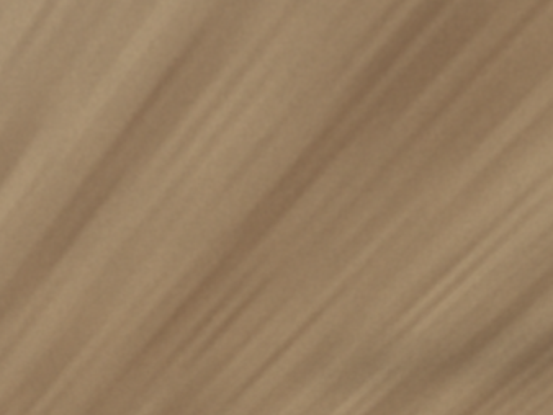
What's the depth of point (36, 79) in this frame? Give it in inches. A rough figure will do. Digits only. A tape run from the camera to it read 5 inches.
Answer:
5
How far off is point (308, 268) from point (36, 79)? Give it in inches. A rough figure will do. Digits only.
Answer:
2
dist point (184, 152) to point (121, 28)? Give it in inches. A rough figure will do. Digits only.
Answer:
1
